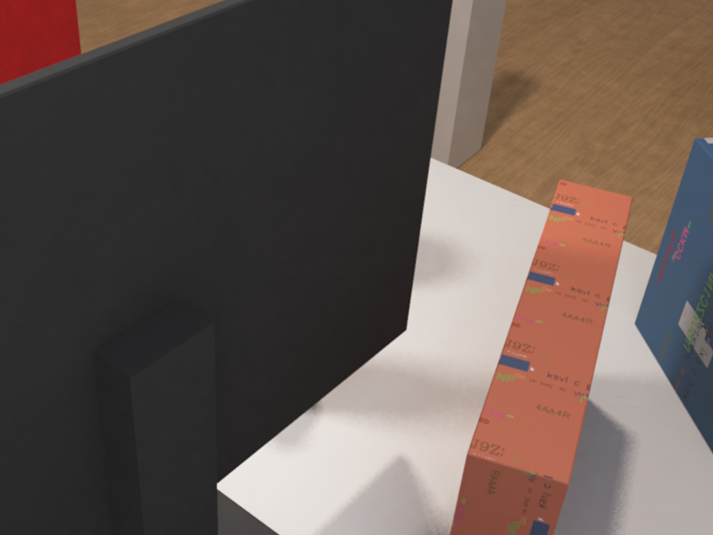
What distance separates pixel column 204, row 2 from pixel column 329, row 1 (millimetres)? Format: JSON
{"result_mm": 2826}
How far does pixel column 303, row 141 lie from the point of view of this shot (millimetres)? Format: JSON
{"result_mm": 550}
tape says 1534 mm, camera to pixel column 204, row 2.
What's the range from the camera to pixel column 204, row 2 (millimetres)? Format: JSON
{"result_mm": 1534}
